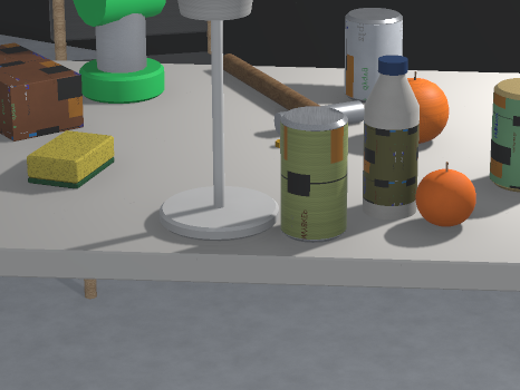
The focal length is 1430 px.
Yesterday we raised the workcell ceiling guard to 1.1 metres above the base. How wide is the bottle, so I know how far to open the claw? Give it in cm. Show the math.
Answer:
Depth: about 144.7 cm
Edges: (364, 136), (418, 137)
Apparent span = sqrt((418 - 364)^2 + (137 - 136)^2) = 54 px
True span = depth * apparent span / focal length = 144.7 * 54 / 1430 = 5.5 cm
